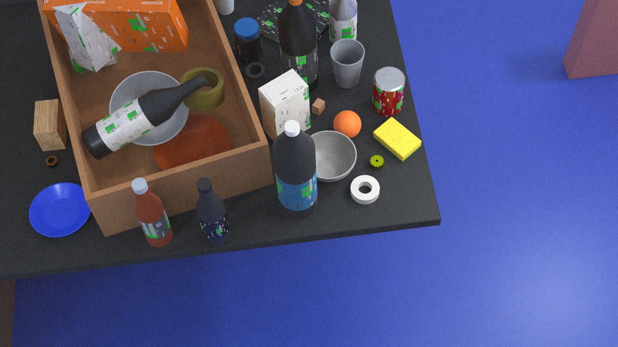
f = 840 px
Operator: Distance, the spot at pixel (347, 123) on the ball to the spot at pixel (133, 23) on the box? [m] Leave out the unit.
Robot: 0.54
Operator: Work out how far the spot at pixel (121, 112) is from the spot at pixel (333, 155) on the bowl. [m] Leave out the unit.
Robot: 0.5
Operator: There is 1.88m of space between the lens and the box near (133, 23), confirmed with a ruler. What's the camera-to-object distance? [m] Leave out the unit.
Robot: 1.88
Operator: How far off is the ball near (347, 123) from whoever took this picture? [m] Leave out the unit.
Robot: 1.91
